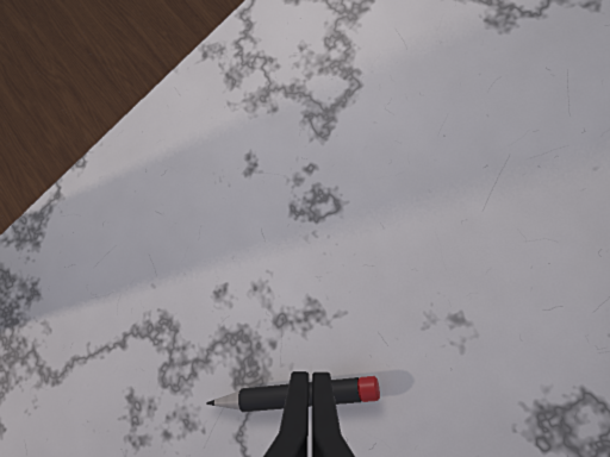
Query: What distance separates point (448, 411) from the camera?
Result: Around 8.3 inches
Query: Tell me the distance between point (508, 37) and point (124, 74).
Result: Around 47.1 inches
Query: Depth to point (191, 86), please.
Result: Around 10.8 inches
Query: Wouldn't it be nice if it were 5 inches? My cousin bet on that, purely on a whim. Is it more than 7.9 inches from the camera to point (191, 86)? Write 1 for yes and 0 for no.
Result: 1
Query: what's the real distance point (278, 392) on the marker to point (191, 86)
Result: Around 7.1 inches
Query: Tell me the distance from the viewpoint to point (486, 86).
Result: Around 9.1 inches
